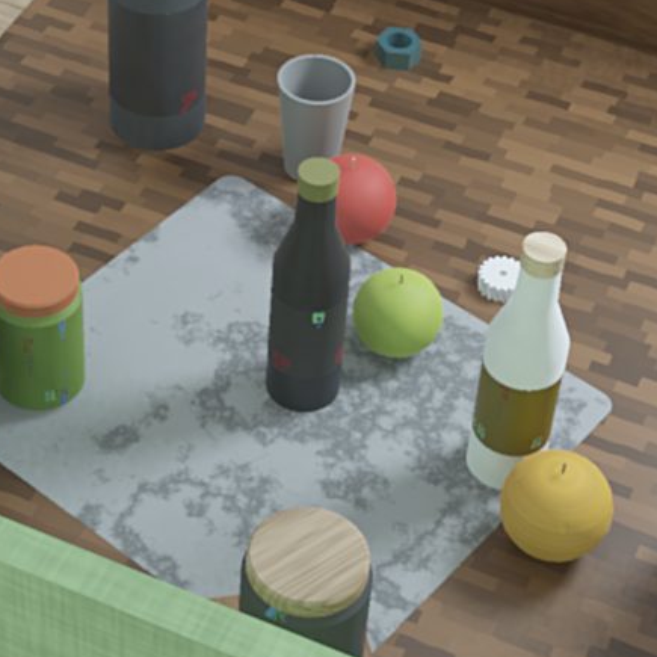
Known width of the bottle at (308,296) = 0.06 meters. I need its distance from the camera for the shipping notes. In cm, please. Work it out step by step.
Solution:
True size ≈ 6.0 cm (given)
Endpoints: (271, 282), (347, 287)
Size in the image = sqrt((347 - 271)^2 + (287 - 282)^2) = 76 px
Focal length ≈ 2040 px
Depth = focal length * true size / size in the image = 2040 * 6.0 / 76 = 161.1 cm
